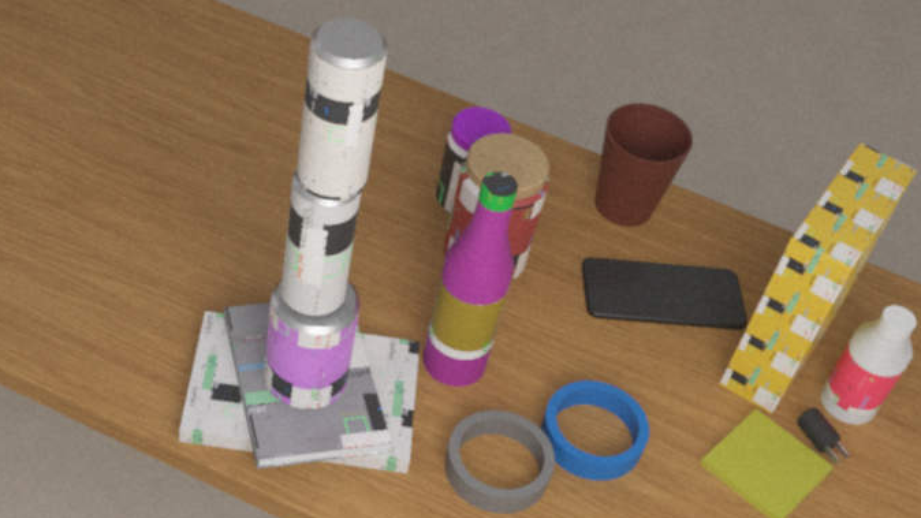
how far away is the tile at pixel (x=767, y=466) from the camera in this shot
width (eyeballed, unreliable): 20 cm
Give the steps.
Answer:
Actual size ≈ 8.6 cm
Edges: (728, 435), (805, 495)
Size in pixels = √((805 - 728)² + (495 - 435)²) = 98 px
Focal length ≈ 1430 px
Distance from the camera = focal length · actual size / size in pixels = 1430 · 8.6 / 98 = 125.5 cm
